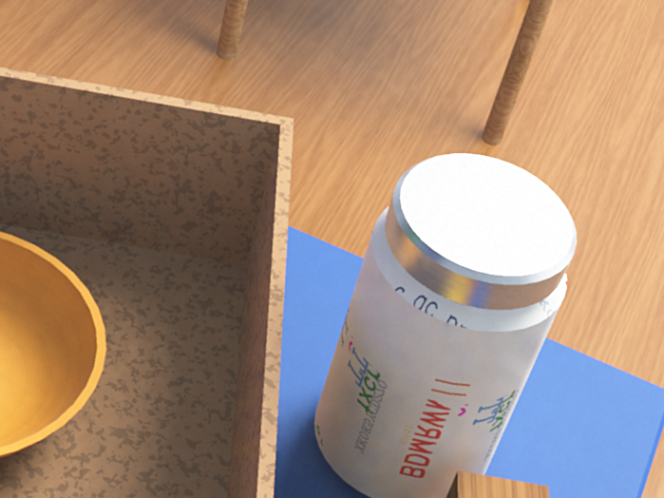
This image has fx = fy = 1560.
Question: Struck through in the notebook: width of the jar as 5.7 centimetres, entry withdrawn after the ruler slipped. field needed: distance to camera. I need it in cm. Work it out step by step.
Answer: Real span: about 6.2 cm
Opposite edges: (353, 291), (530, 370)
Span in the image = sqrt((530 - 353)^2 + (370 - 291)^2) = 194 px
Depth = focal length * real span / span in the image = 1560 * 6.2 / 194 = 49.9 cm
